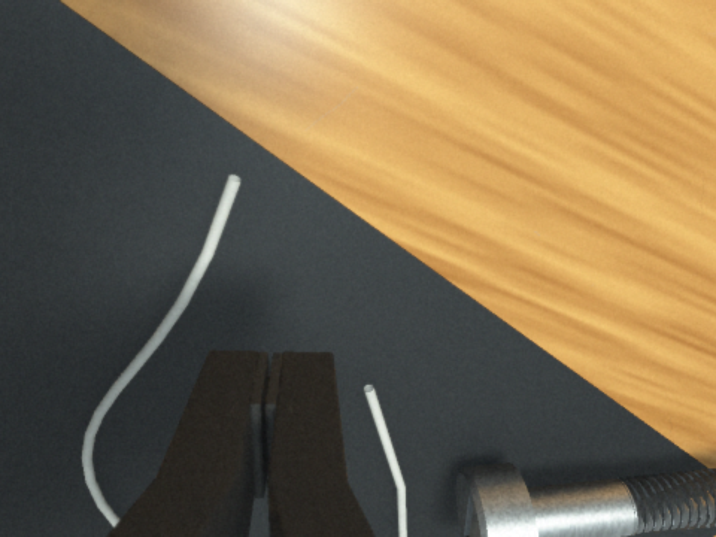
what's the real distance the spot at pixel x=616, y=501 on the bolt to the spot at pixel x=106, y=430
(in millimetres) about 178 millimeters
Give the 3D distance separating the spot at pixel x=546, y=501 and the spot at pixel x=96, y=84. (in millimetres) about 195 millimeters
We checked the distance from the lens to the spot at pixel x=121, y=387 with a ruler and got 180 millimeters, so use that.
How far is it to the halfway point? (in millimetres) 90 millimeters
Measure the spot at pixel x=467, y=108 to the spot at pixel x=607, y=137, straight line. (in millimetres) about 38 millimeters
